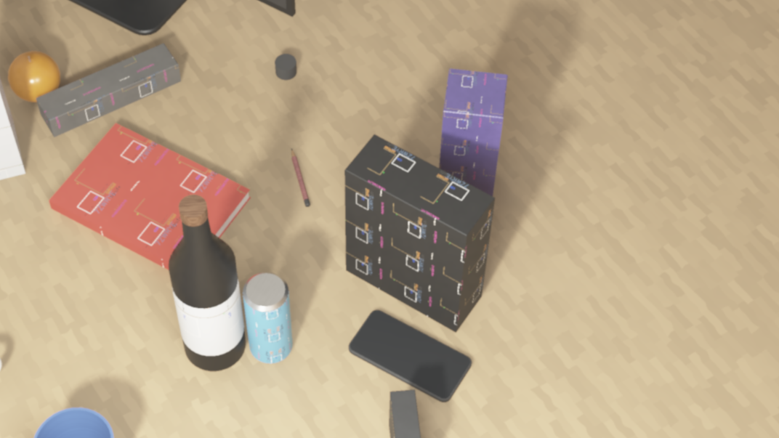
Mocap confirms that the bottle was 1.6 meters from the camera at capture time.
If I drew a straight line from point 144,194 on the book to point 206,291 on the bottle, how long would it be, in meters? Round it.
0.3 meters
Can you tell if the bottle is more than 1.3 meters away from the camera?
yep
